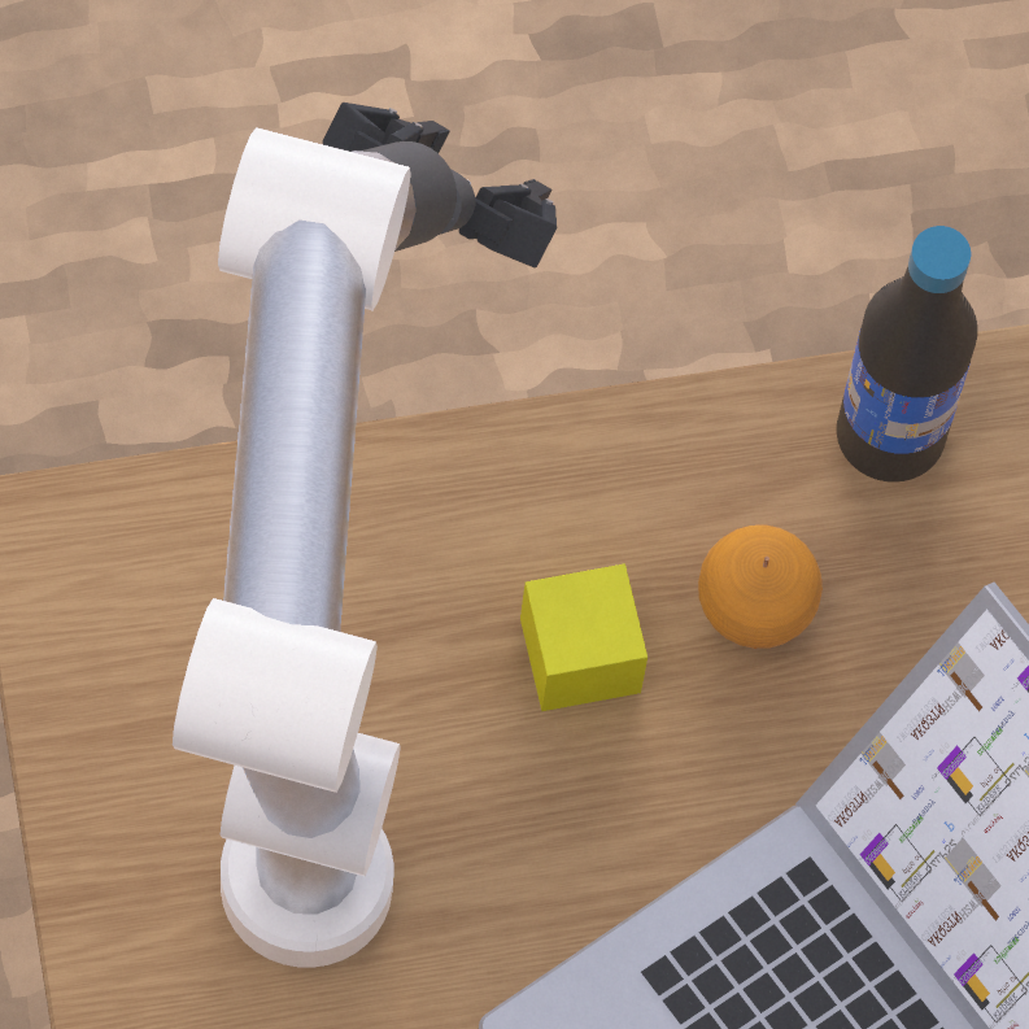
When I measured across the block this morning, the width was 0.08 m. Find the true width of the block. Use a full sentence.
The width across the block works out to 0.08 m.
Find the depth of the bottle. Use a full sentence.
The z-distance from the camera to the bottle is 3.82 m.
